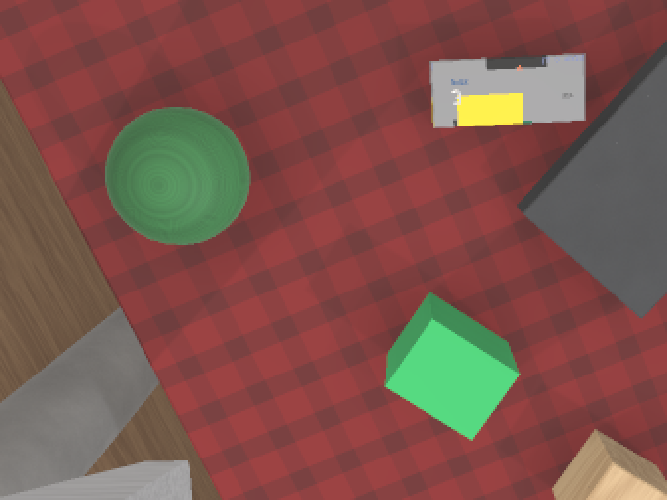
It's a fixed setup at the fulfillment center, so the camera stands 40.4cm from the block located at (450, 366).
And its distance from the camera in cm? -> 40.4
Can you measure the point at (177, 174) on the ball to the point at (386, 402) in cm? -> 17.6
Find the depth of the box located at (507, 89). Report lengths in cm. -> 40.2
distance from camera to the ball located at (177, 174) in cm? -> 38.1
